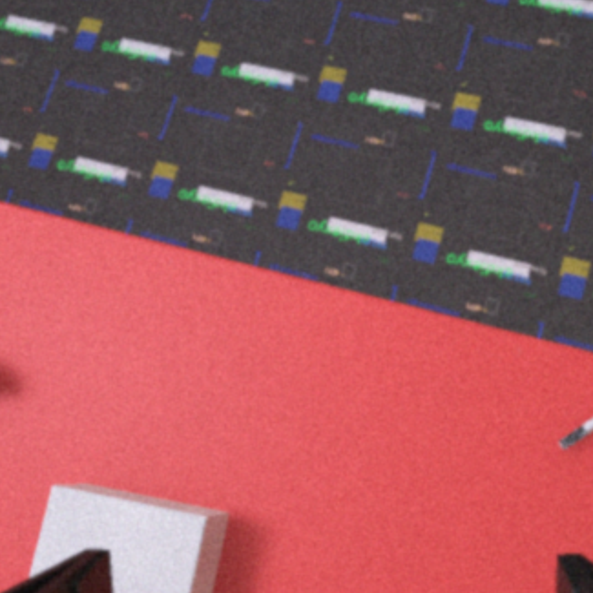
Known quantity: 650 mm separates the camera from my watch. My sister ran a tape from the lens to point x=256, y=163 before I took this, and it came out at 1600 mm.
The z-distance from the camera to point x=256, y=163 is 1600 mm.
